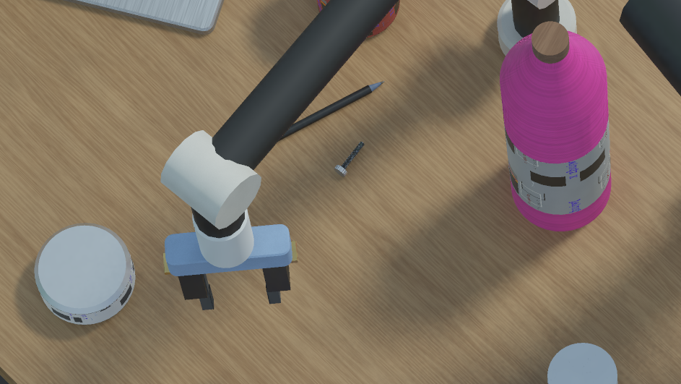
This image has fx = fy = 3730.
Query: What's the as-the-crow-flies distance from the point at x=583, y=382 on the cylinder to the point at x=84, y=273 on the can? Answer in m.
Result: 0.44 m.
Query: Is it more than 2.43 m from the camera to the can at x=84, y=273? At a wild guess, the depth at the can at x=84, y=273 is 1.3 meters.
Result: Yes.
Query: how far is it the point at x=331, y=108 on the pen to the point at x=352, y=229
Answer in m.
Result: 0.11 m.
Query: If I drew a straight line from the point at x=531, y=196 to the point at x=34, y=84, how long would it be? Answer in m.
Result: 0.47 m.
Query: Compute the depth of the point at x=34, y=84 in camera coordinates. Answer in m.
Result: 3.35 m.
